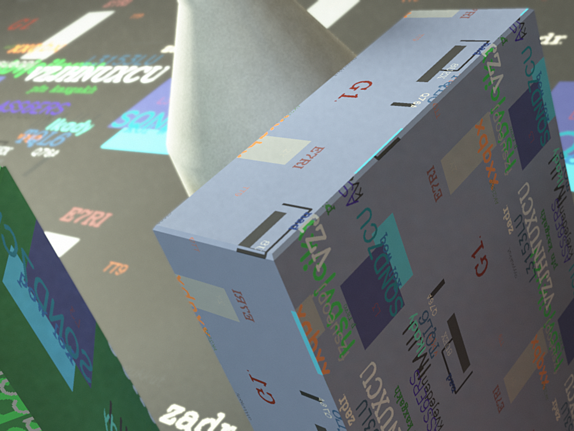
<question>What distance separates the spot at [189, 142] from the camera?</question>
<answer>Approx. 260 mm</answer>
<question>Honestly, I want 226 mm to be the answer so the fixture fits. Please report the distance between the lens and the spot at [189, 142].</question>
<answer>Approx. 260 mm</answer>
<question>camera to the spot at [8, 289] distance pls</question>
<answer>Approx. 205 mm</answer>
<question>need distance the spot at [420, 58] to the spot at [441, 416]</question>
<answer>Approx. 82 mm</answer>
